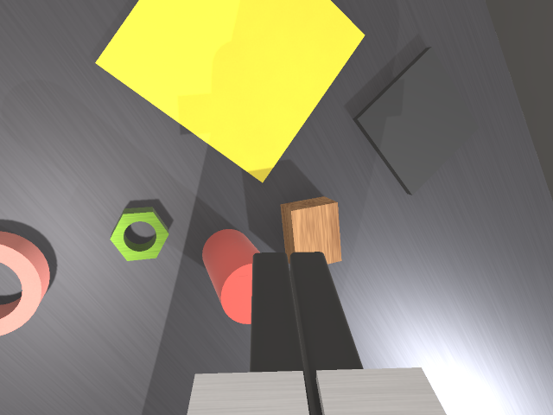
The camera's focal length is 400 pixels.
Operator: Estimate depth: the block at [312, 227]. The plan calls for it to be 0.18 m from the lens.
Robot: 0.237 m
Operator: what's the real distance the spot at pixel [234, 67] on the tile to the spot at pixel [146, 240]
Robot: 0.108 m
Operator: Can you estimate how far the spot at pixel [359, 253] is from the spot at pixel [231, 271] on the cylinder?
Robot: 0.118 m
